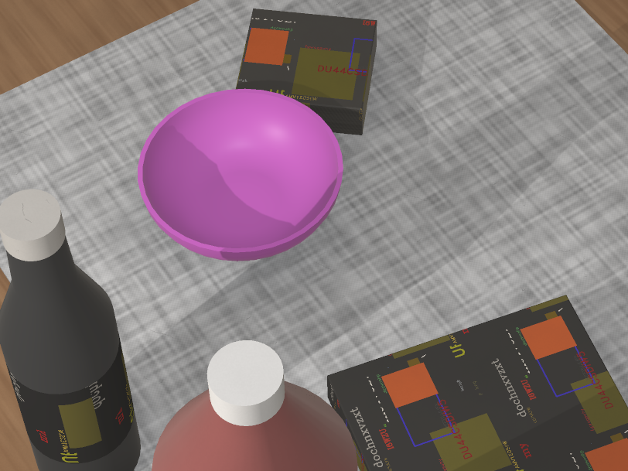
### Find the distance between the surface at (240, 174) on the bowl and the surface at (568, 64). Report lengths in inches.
~9.3 inches

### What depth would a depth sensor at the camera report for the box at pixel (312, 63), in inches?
~46.4 inches

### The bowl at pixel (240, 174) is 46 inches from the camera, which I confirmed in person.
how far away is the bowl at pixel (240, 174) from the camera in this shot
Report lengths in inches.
46 inches

